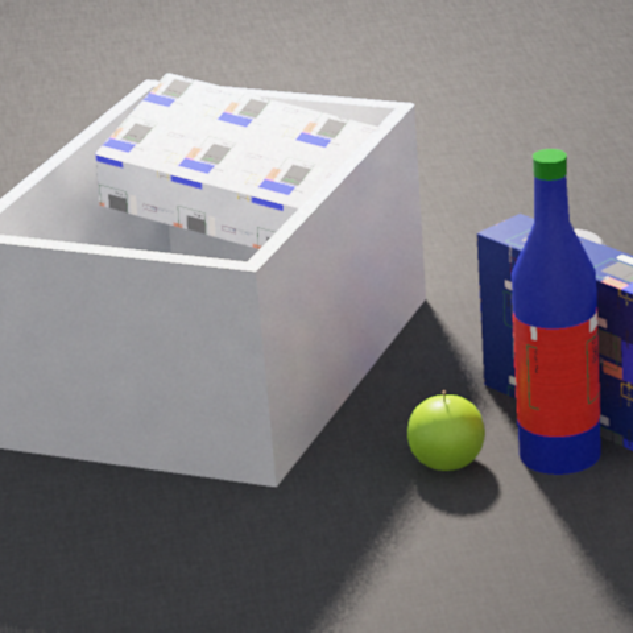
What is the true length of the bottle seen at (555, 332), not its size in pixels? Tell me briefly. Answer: Roughly 0.31 metres at its longest.
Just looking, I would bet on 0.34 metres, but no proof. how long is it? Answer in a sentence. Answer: It comes to about 0.31 metres.
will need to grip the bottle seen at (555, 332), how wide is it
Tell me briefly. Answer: Around 0.08 metres, I'd say.
